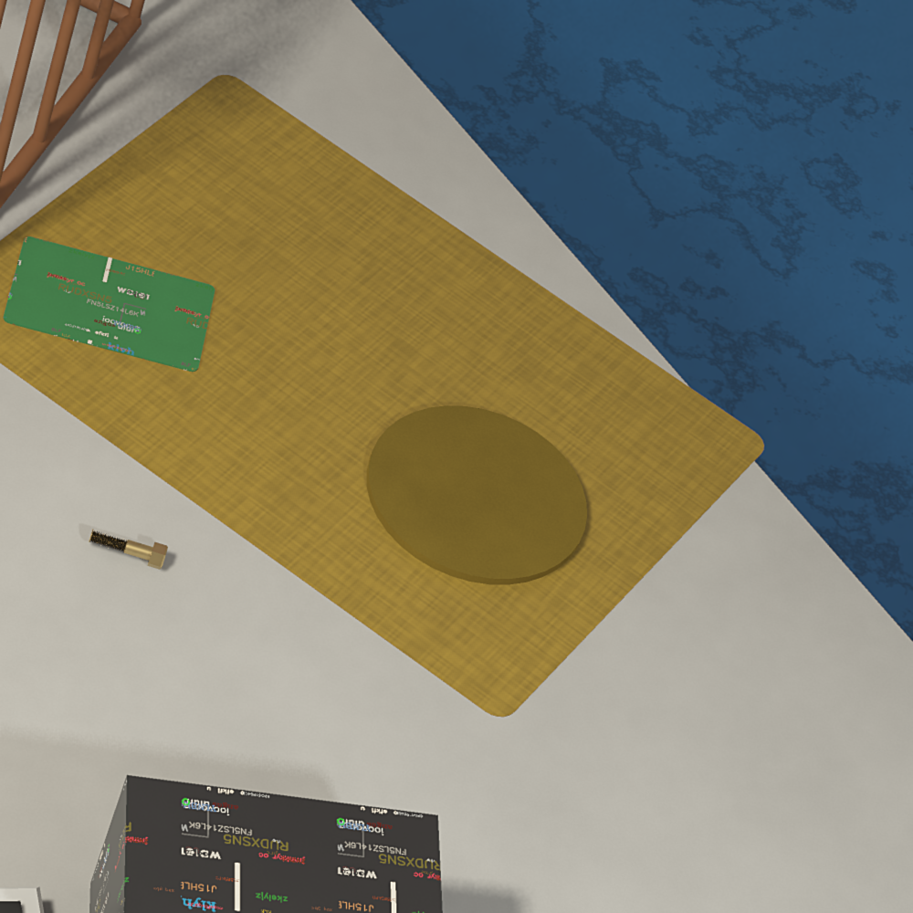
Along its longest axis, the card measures 0.09 metres.
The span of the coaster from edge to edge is 0.1 metres.
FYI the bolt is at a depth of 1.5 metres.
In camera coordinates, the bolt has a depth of 1.5 metres.
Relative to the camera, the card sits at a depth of 1.59 metres.
